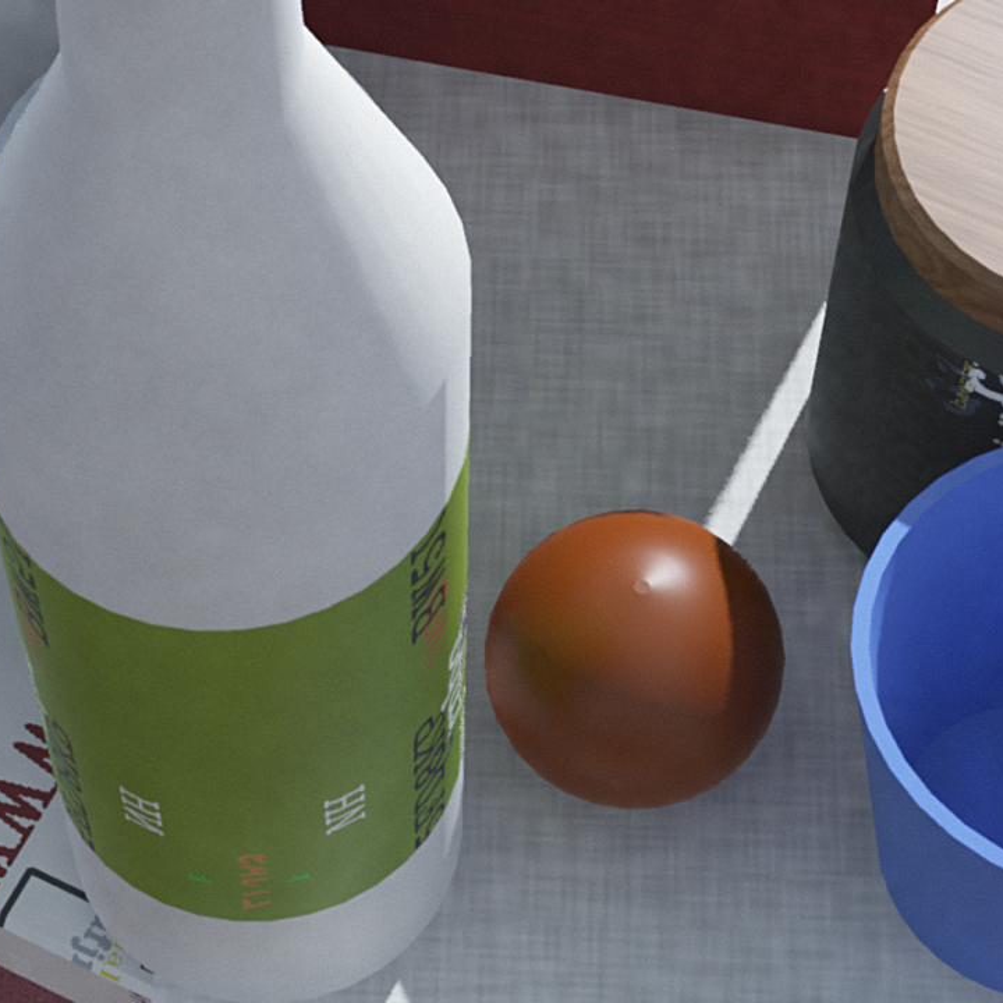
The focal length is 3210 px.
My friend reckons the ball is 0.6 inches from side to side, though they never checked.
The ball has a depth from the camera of 22.8 inches.
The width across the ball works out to 2.2 inches.
